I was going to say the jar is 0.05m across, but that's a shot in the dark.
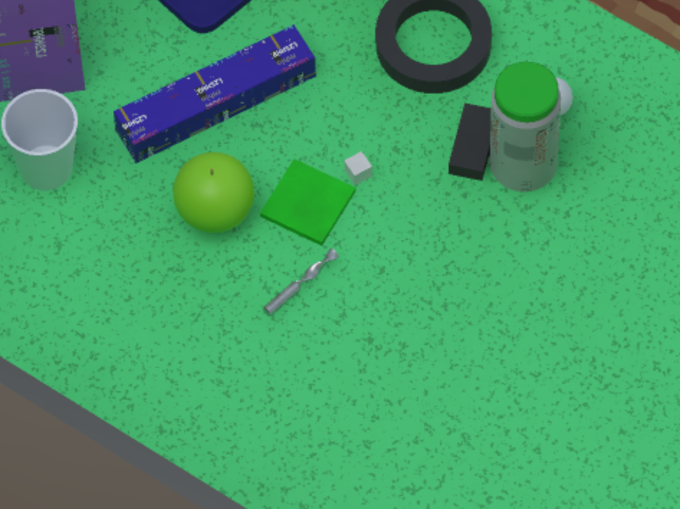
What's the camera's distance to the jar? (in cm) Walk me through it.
Real span ≈ 6.4 cm
Endpoints: (490, 126), (558, 126)
Apparent span = 558 − 490 = 68 px
Focal length ≈ 4510 px
Distance = focal length × real span / apparent span = 4510 × 6.4 / 68 = 424.5 cm
